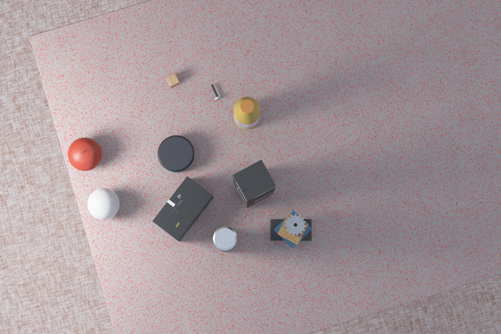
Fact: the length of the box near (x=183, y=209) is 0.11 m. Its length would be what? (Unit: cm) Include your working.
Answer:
True span ≈ 11.0 cm (as stated)
There's nothing to calculate: the length is 11.0 cm.
